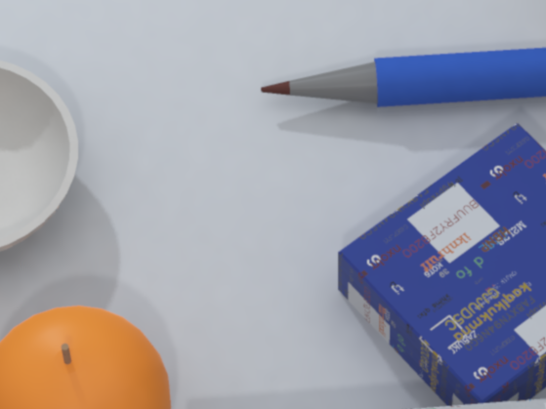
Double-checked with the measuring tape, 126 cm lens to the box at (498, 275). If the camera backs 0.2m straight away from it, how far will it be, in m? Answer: 1.46m
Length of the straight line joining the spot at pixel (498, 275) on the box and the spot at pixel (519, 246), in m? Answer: approx. 0.018m
